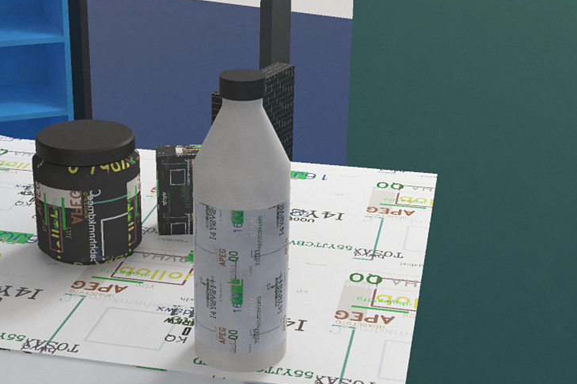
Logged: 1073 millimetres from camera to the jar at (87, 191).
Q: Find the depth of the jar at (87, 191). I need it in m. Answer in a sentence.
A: The z-distance from the camera to the jar at (87, 191) is 1.073m.
